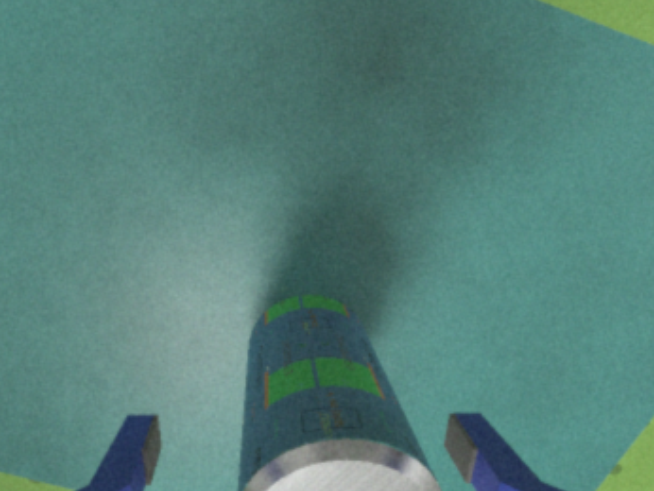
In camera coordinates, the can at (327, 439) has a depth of 4.9 inches.
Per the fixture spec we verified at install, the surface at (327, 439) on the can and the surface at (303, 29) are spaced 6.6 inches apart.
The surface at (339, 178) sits 8.6 inches from the camera.
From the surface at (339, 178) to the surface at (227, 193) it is 2.1 inches.
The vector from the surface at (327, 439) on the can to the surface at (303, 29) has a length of 6.6 inches.
